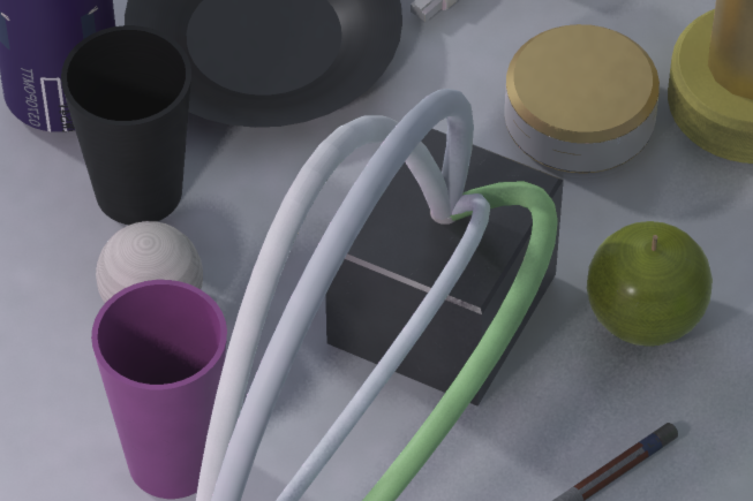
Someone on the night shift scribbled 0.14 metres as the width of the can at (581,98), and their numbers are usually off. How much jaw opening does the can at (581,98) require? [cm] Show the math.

Depth ~ 167.2 cm
Endpoints: (505, 93), (657, 104)
Span in pixels = sqrt((657 - 505)**2 + (104 - 93)**2) = 152 px
Focal length ~ 3040 px
Real span = depth * span in pixels / focal length = 167.2 * 152 / 3040 = 8.4 cm
